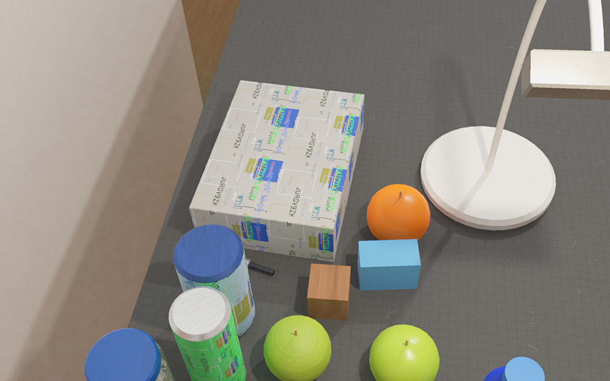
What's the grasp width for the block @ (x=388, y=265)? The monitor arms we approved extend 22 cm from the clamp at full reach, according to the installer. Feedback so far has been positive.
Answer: Edge to edge, the block @ (x=388, y=265) spans 6 cm.
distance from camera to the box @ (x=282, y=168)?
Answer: Measured from the camera, the box @ (x=282, y=168) is 78 cm away.
